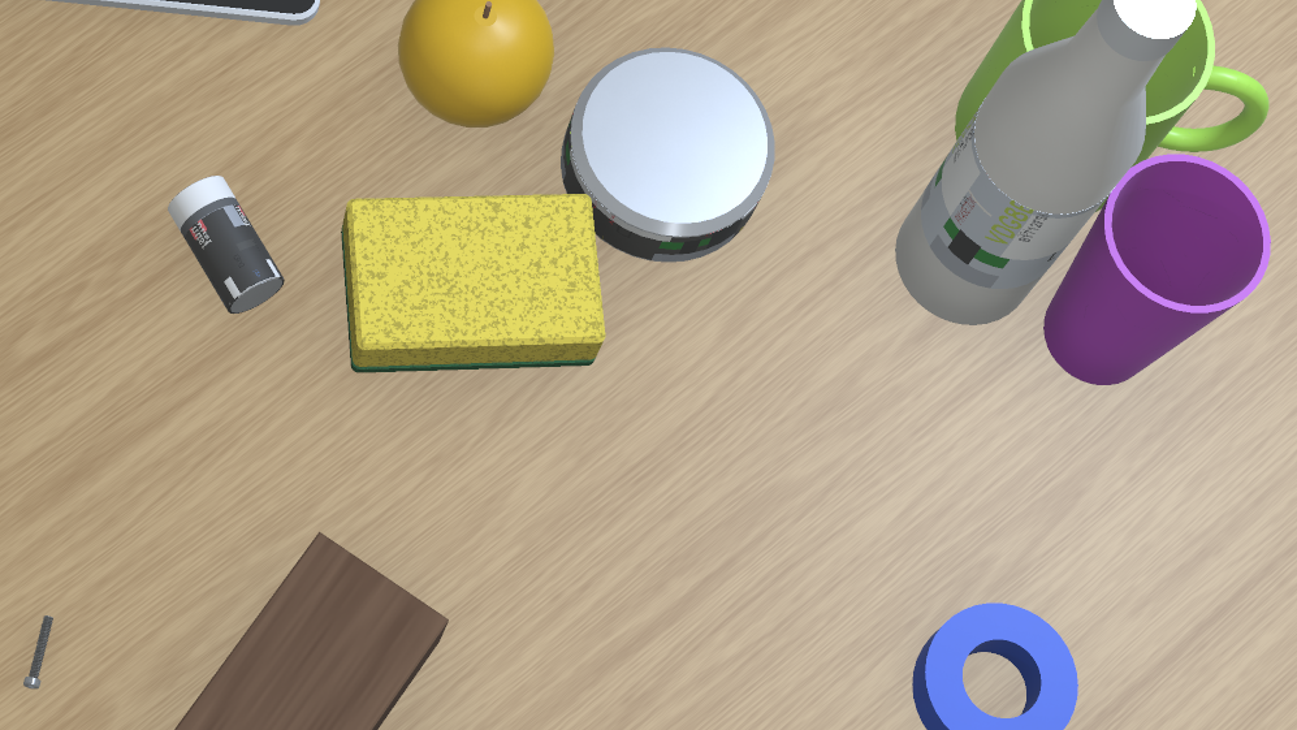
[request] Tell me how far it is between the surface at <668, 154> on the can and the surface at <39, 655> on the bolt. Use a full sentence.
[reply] A string stretched from the surface at <668, 154> on the can to the surface at <39, 655> on the bolt would measure 32.2 cm.
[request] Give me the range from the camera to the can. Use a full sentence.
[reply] Along the camera's viewing axis, the can is 118.4 cm out.
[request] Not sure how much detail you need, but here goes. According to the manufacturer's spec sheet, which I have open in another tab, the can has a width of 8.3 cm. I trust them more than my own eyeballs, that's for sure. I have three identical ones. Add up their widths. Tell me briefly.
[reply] That comes to 24.9 cm.
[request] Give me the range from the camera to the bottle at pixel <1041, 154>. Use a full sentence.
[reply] The distance from the camera to the bottle at pixel <1041, 154> is 107.2 cm.
